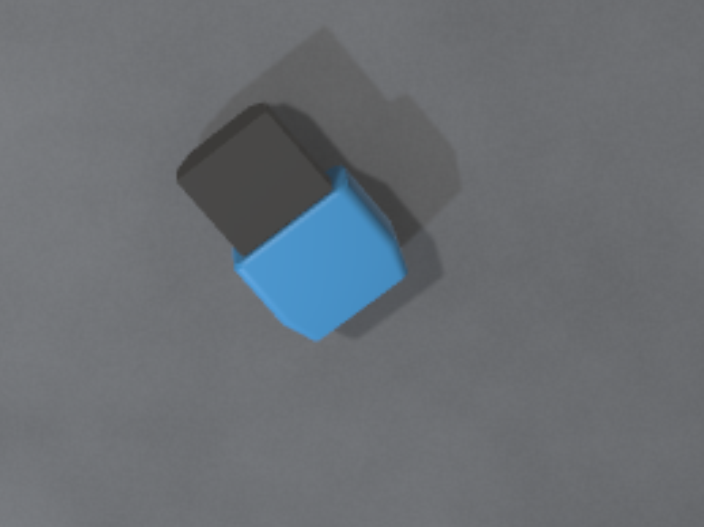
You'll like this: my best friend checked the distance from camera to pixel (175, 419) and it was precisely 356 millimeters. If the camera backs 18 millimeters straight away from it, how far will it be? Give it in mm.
That would be 374 millimeters.
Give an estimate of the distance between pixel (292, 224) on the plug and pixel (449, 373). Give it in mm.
It comes to 48 millimeters.
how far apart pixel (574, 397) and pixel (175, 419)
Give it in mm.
75 millimeters
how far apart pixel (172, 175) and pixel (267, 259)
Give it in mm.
24 millimeters
